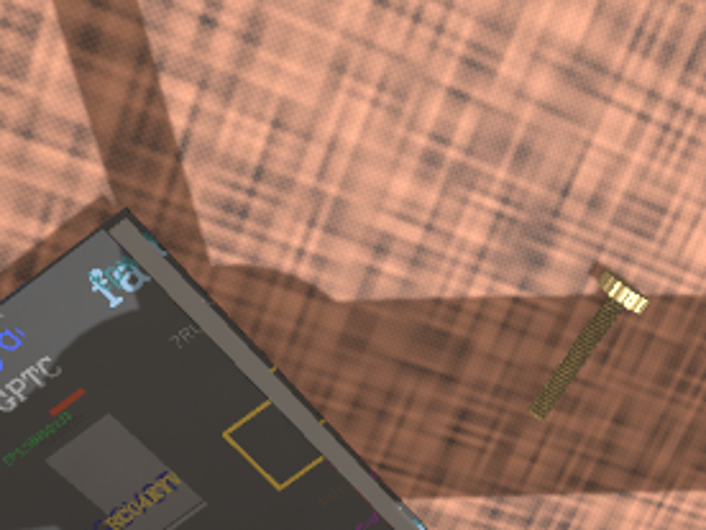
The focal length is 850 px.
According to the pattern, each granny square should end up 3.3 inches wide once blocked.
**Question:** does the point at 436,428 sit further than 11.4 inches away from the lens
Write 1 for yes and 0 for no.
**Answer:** 0

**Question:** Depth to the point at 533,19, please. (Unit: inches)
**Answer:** Relative to the camera, the point at 533,19 sits at a depth of 8 inches.

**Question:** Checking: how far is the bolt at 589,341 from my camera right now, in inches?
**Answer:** The scene depth at the bolt at 589,341 is 8.5 inches.

